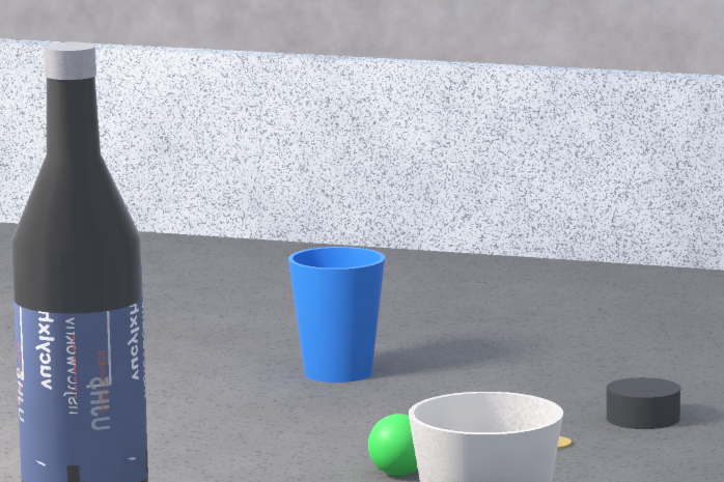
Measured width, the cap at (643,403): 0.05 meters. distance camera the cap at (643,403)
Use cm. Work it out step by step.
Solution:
True size ≈ 5.0 cm (your figure)
Opposite edges: (606, 403), (679, 403)
Apparent size = 679 - 606 = 73 px
Focal length ≈ 3320 px
Depth = focal length × true size / apparent size = 3320 × 5.0 / 73 = 227.4 cm
